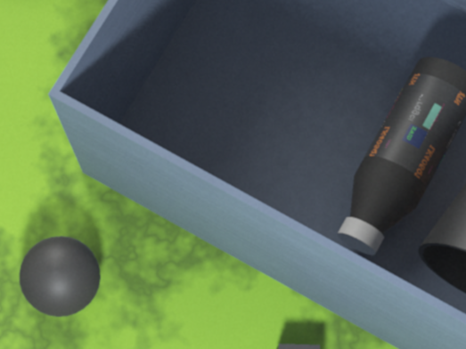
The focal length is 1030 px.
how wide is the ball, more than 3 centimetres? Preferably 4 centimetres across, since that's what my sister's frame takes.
yep
